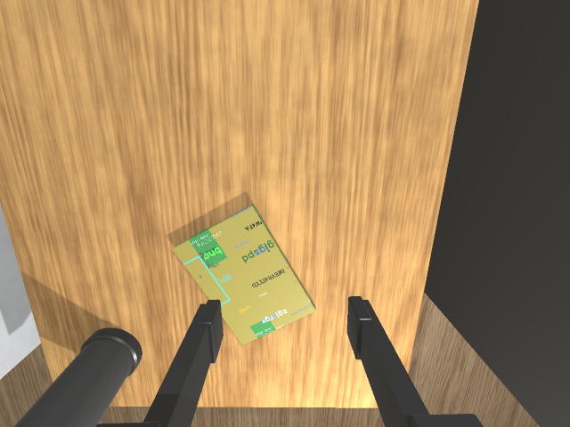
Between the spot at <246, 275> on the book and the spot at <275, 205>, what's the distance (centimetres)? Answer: 11.3 centimetres
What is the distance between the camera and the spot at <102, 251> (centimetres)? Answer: 41.2 centimetres
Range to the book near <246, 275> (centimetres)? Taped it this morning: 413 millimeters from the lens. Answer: 41.3 centimetres
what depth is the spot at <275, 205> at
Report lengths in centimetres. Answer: 39.4 centimetres
